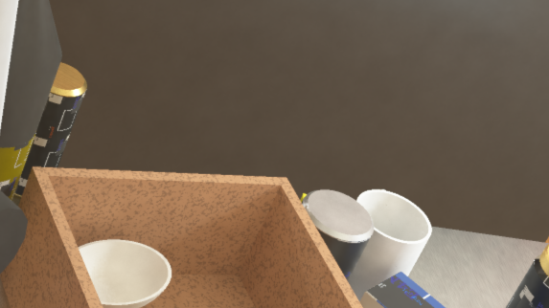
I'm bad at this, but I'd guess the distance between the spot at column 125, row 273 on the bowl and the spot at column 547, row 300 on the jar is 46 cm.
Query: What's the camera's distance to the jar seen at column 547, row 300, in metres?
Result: 1.48
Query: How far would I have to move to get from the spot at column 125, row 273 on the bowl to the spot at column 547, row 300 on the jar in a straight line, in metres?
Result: 0.42
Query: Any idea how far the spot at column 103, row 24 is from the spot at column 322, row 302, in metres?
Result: 0.56
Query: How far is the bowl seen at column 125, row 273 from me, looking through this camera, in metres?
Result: 1.36
